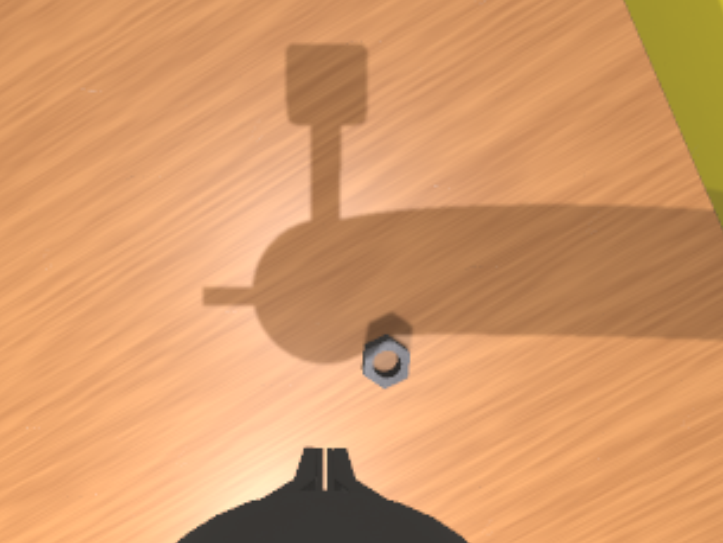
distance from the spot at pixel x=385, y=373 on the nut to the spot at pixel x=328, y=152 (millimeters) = 163
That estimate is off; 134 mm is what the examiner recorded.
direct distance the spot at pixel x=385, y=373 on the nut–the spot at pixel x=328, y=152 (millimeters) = 134
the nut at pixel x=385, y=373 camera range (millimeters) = 314
